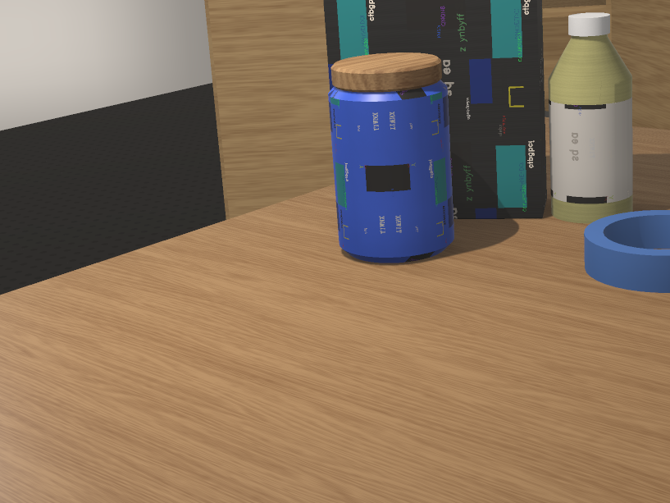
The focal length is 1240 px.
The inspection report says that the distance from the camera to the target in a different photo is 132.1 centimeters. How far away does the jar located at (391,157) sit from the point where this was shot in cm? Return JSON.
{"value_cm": 82.4}

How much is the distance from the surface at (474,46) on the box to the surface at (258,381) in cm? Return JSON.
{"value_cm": 34.5}

